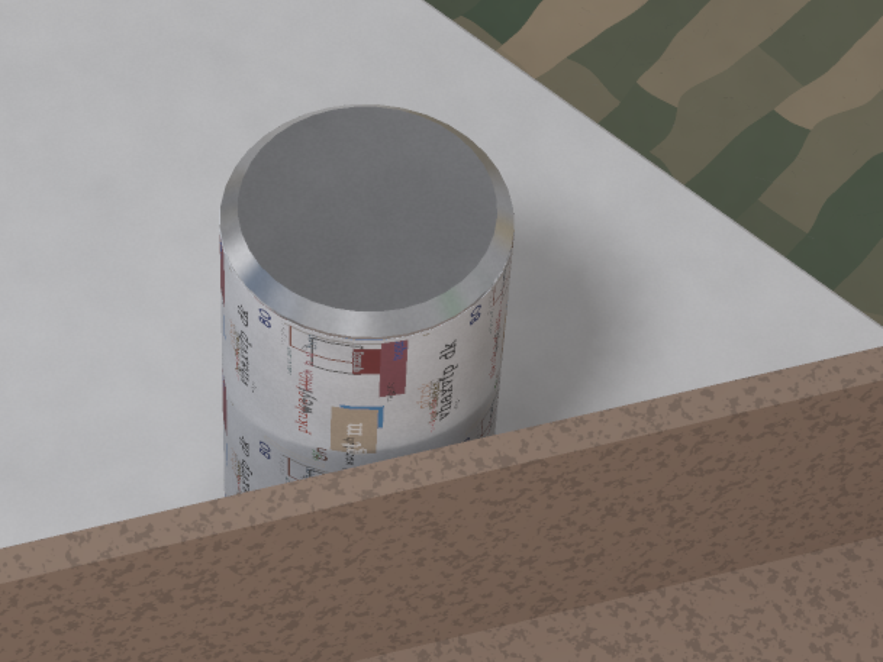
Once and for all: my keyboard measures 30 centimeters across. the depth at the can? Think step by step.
Real size: about 6.5 cm
Edges: (220, 301), (507, 296)
Size in pixels = sqrt((507 - 220)^2 + (301 - 296)^2) = 287 px
Focal length: about 3430 px
Distance from the camera = focal length * real size / size in pixels = 3430 * 6.5 / 287 = 77.7 cm
